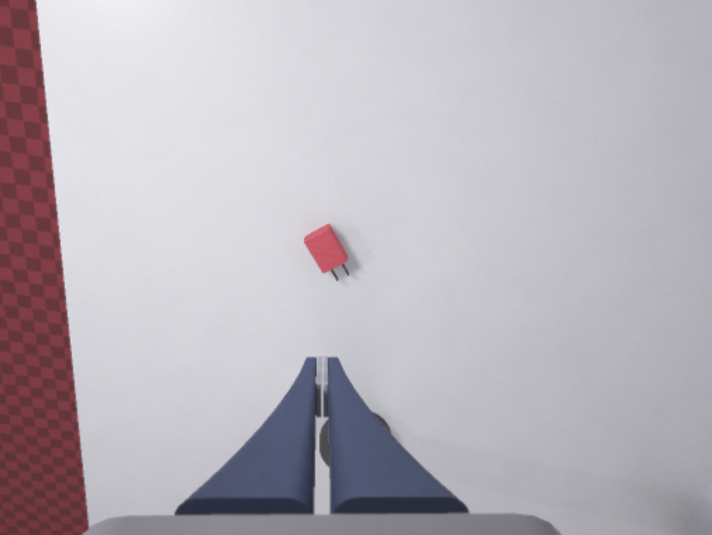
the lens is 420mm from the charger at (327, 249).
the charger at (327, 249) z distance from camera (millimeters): 420
